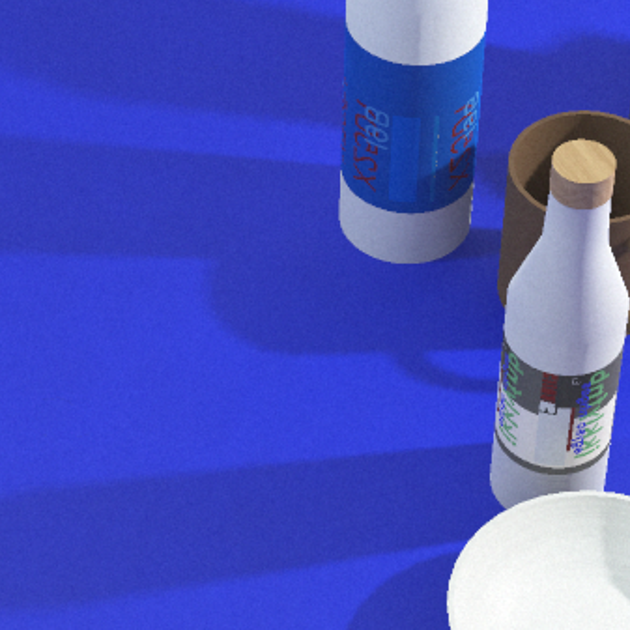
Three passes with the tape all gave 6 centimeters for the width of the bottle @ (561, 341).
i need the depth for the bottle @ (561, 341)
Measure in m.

1.4 m

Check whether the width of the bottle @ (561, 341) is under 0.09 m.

yes

